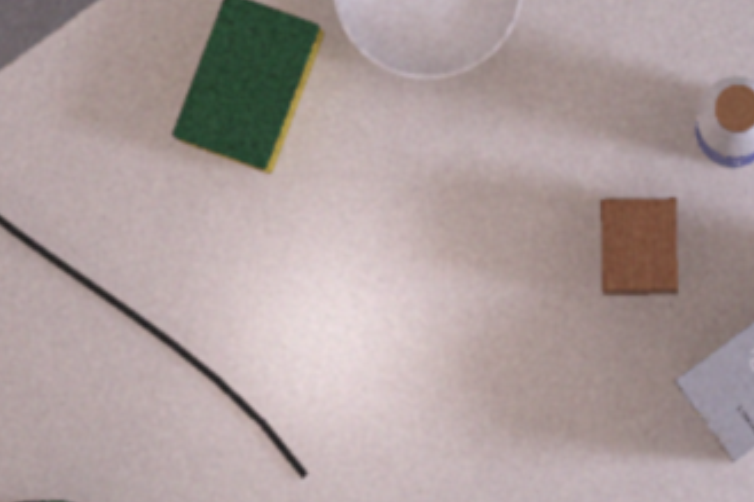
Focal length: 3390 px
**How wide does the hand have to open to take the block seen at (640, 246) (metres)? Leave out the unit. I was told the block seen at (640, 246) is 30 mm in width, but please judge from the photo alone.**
0.05

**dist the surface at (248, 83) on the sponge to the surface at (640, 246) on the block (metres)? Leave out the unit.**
0.29

